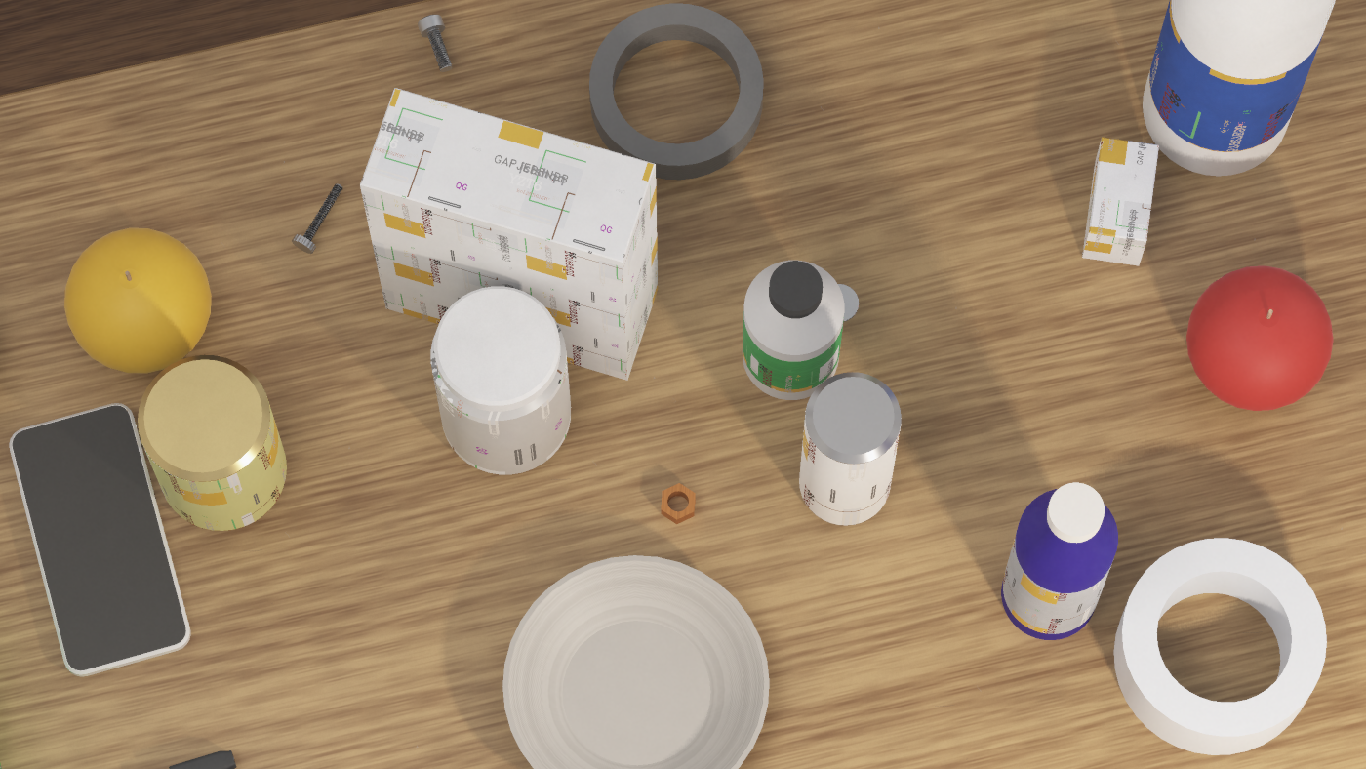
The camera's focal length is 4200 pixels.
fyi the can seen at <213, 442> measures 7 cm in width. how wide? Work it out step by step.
Physical size = 7.0 cm (given)
So the width is 7.0 cm.
